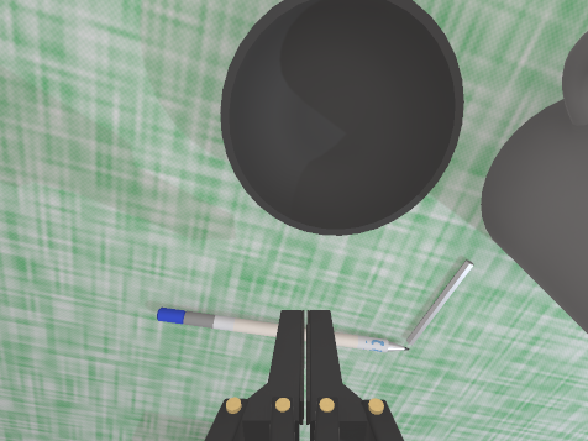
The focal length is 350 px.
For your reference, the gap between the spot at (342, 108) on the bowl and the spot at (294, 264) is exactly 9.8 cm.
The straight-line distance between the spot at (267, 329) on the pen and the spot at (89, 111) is 16.2 cm.
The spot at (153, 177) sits 19.8 cm from the camera.
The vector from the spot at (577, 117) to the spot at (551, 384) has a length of 22.7 cm.
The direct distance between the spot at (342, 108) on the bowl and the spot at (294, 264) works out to 9.8 cm.
